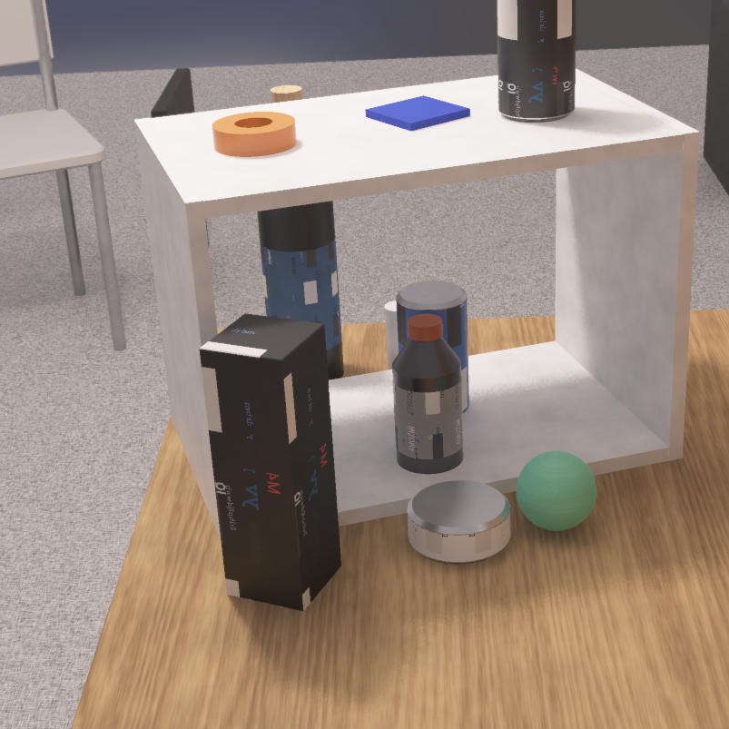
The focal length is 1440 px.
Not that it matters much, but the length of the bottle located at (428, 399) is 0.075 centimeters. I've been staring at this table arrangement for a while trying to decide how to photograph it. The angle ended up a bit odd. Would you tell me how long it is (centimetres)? It looks closer to 14.2 centimeters, so I'd double-check that 0.075 centimeters.
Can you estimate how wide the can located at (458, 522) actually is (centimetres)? About 8.3 centimeters
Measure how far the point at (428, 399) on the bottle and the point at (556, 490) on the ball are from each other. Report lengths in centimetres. About 14.7 centimeters
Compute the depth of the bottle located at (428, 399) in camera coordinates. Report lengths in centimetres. About 124.6 centimeters
